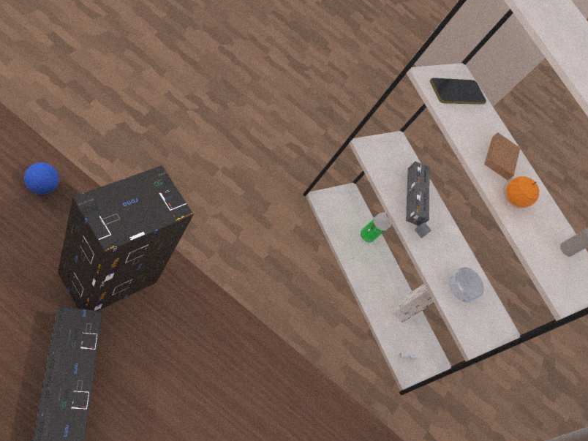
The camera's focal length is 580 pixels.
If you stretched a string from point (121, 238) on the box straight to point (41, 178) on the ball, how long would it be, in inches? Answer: 8.6 in
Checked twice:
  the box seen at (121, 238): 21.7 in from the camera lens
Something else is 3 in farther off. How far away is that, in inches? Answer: 24.7 in
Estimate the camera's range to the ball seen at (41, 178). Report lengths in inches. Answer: 27.7 in
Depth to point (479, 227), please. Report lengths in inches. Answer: 82.9 in
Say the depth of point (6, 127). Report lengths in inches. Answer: 29.8 in
